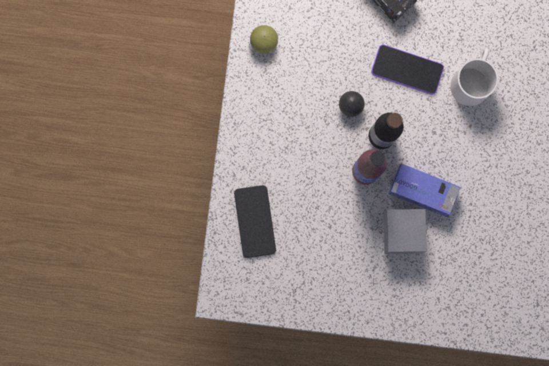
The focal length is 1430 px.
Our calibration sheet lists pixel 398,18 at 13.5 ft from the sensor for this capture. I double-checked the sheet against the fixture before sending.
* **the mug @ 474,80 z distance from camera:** 13.5 ft
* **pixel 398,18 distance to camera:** 13.5 ft
